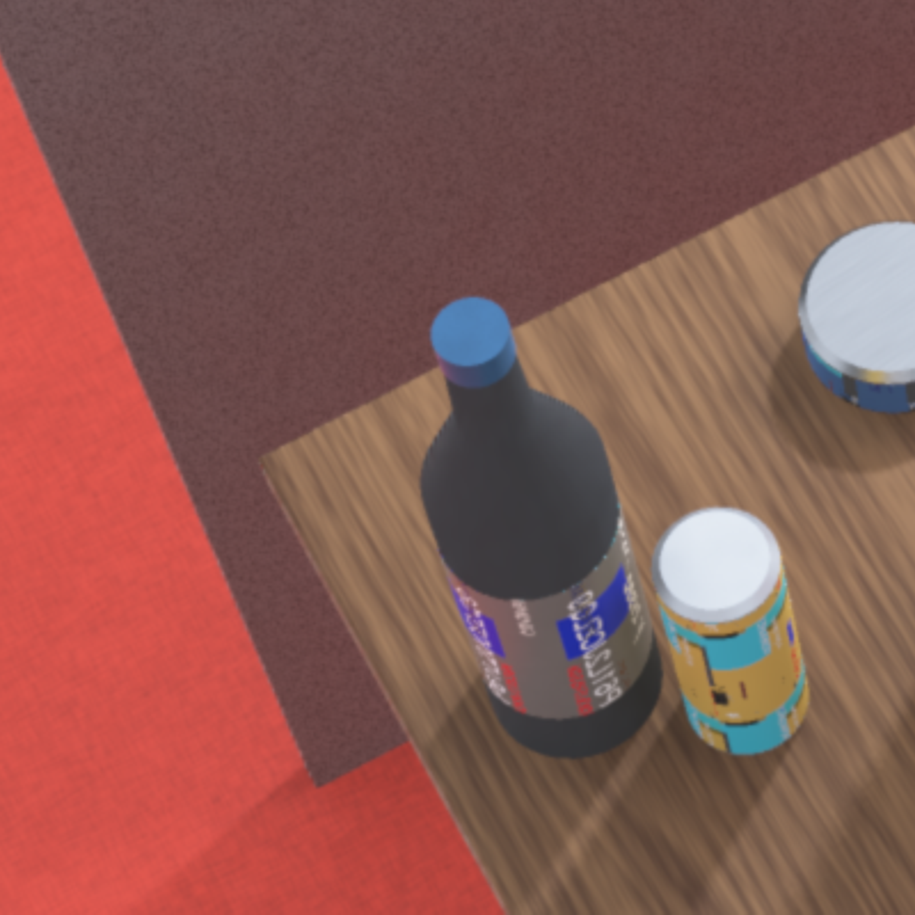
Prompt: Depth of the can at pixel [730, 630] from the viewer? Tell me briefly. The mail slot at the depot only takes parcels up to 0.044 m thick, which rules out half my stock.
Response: 1.92 m or so.

